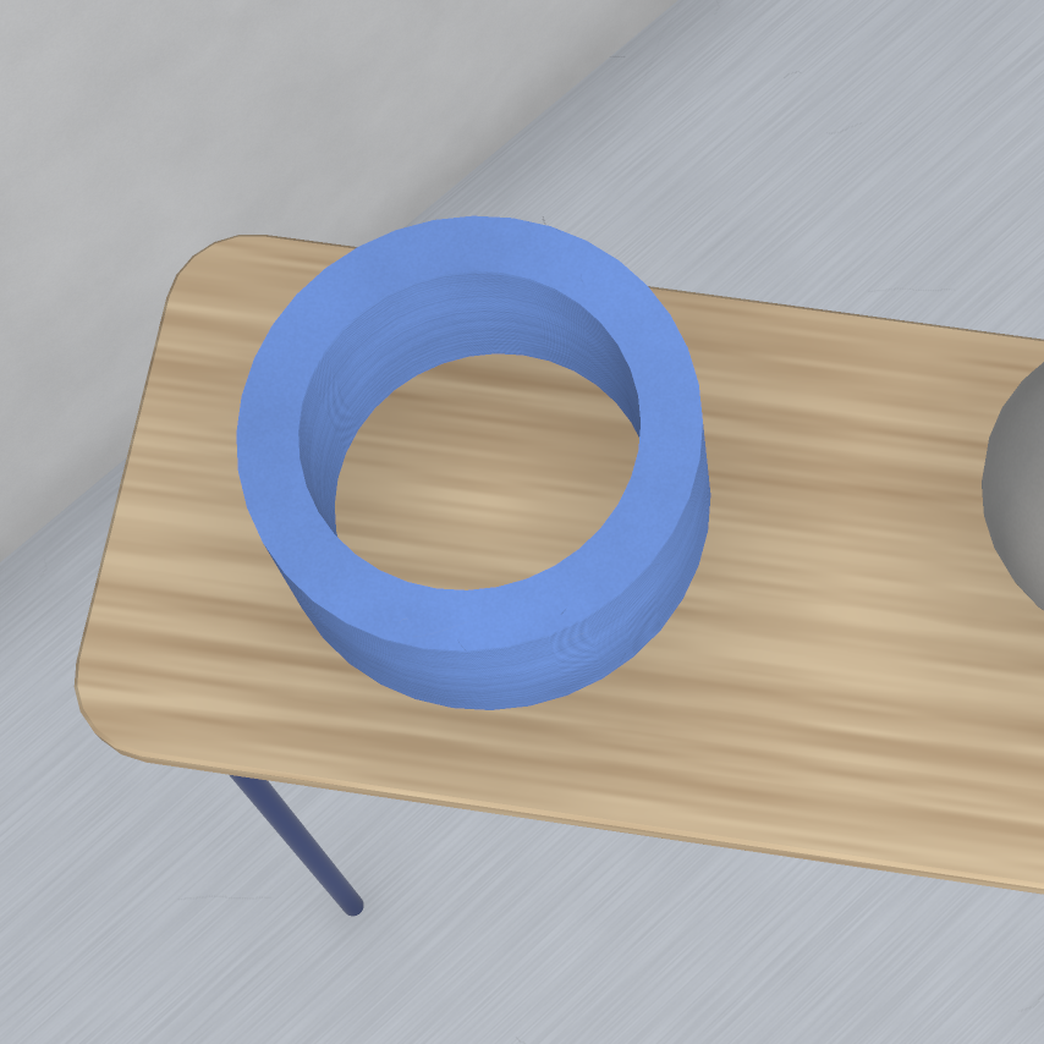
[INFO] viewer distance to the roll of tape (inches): 25
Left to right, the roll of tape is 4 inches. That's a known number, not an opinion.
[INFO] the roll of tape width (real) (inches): 4
